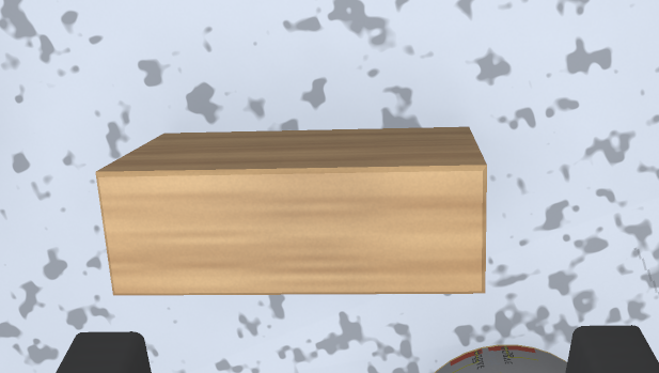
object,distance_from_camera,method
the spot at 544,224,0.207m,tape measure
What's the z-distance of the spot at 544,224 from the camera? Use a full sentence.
In camera coordinates, the spot at 544,224 has a depth of 0.207m.
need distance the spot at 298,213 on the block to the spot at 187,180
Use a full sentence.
Measured point to point, the spot at 298,213 on the block and the spot at 187,180 are 0.028m apart.
